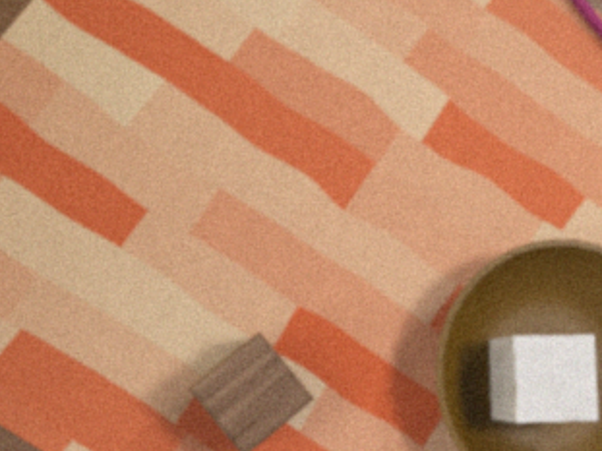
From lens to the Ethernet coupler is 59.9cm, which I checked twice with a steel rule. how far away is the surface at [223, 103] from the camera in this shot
Approximately 36.1cm.
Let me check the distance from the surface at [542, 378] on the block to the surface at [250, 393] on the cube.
Approximately 11.3cm.
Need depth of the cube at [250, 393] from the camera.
Approximately 30.6cm.
